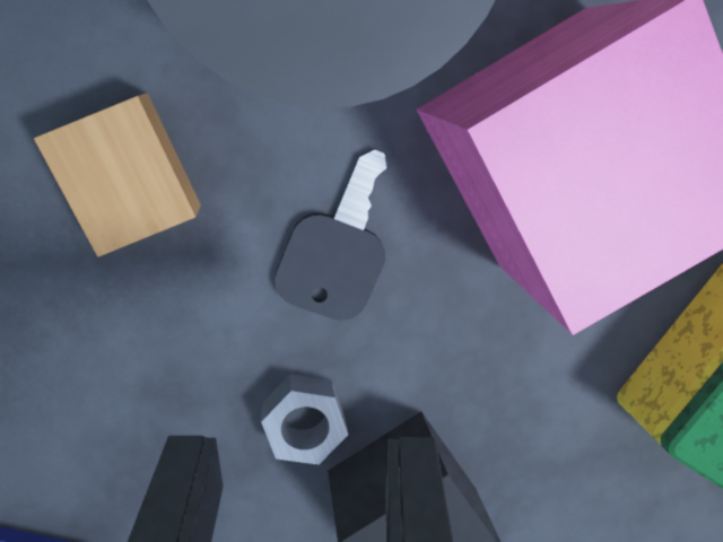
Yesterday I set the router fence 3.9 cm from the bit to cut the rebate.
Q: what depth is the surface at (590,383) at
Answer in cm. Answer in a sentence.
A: The depth of the surface at (590,383) is 19.6 cm.
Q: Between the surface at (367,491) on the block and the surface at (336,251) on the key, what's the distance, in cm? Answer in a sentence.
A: The 3D distance between the surface at (367,491) on the block and the surface at (336,251) on the key comes to 6 cm.
